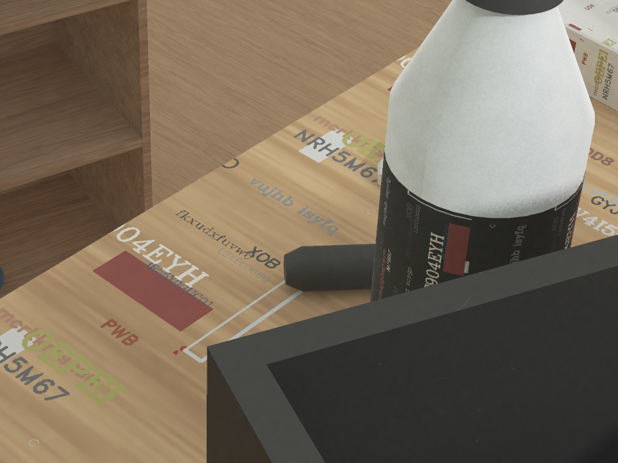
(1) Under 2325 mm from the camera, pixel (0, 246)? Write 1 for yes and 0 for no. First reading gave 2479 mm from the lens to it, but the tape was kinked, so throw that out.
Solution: 1.
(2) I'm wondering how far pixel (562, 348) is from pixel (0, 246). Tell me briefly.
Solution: About 1690 mm.
